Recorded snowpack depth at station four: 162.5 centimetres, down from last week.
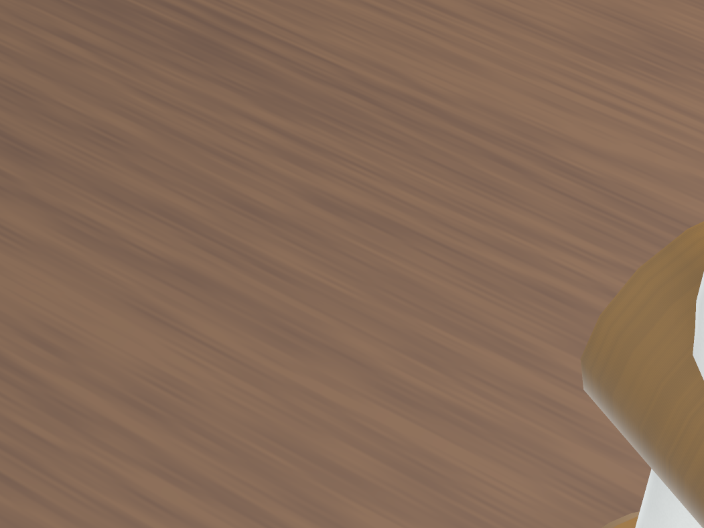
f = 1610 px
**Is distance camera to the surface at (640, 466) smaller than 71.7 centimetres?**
Yep

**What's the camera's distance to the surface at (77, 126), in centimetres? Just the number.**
73.1

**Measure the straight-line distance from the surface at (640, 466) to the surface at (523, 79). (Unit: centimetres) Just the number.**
22

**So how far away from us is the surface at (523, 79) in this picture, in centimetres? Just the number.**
75.7

